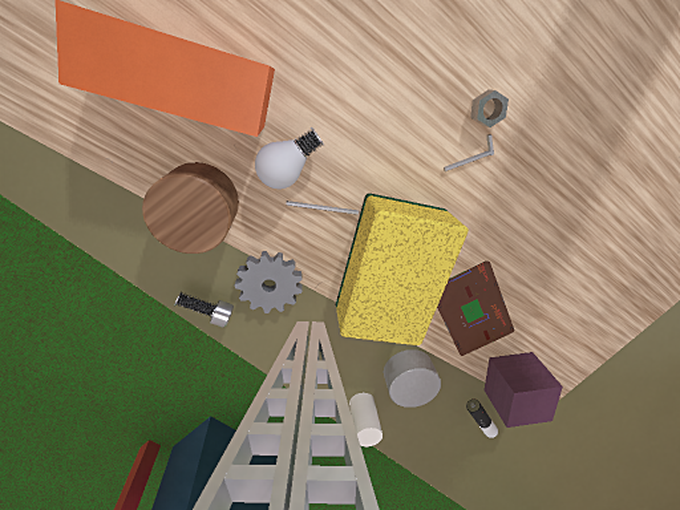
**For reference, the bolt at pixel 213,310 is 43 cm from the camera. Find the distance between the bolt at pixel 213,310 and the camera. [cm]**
43

